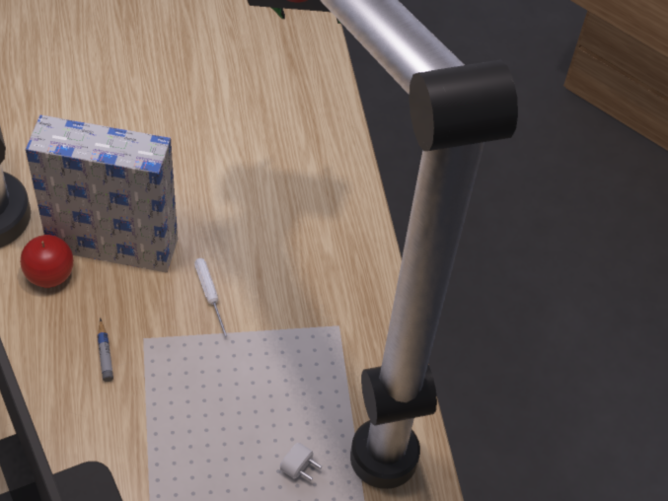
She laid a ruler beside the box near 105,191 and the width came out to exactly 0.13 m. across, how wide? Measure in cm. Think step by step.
Real span ~ 13.0 cm (your figure)
There's nothing to calculate: the width is 13.0 cm.
